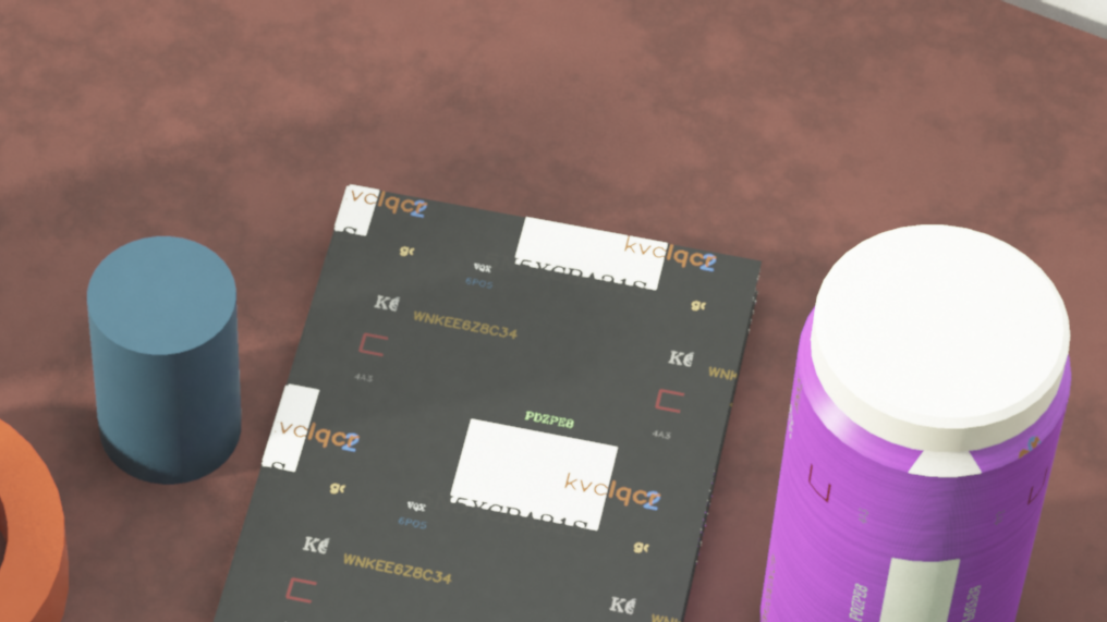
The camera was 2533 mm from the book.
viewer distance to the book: 2533 mm
